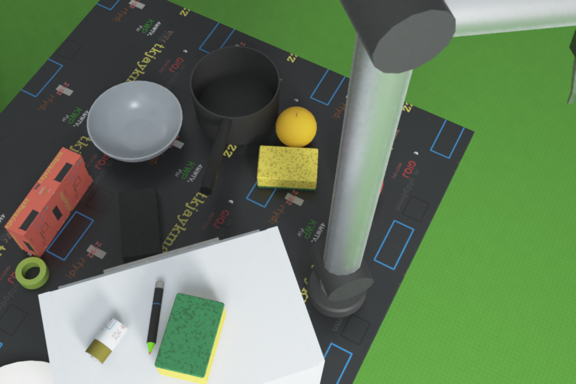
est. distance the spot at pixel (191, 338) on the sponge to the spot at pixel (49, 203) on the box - 51.3 cm
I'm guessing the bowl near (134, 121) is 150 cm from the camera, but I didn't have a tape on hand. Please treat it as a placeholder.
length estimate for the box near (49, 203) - 18.7 cm
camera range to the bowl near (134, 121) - 142.3 cm
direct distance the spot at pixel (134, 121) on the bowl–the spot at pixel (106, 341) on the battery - 64.9 cm
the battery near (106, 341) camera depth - 86.3 cm
